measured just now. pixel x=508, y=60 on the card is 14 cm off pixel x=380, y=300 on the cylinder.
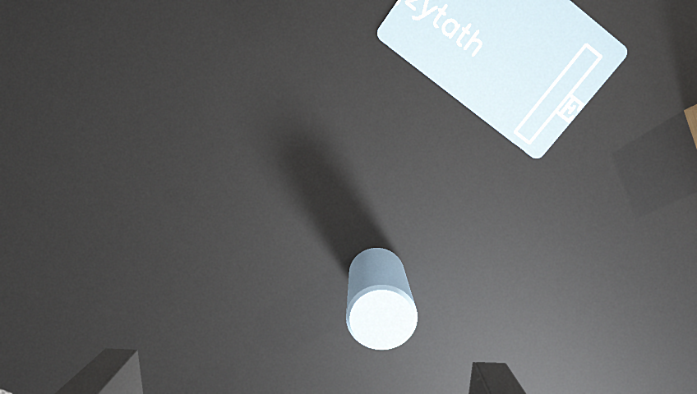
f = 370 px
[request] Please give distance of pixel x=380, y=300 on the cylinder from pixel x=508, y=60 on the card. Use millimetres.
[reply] 140 millimetres
